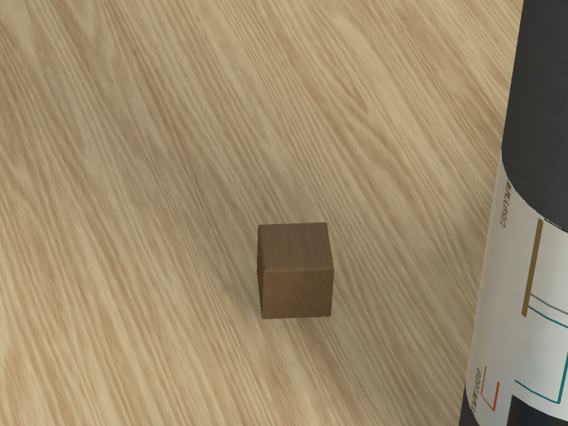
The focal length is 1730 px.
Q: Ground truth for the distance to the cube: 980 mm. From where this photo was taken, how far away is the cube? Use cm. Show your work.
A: Distance = 98.0 cm (from the question)
There's nothing to calculate: the depth is 98.0 cm.
